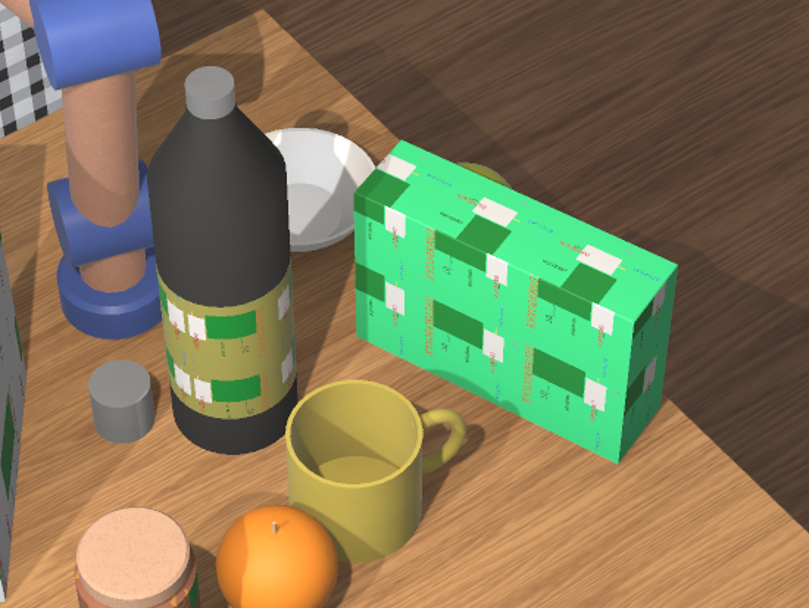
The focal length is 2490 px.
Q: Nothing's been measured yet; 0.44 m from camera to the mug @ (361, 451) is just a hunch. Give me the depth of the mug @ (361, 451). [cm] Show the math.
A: True span ≈ 10.1 cm
Edge pixels: (287, 426), (422, 499)
Apparent span = √((422 - 287)² + (499 - 426)²) = 153 px
Distance = focal length · true span / apparent span = 2490 · 10.1 / 153 = 164.4 cm
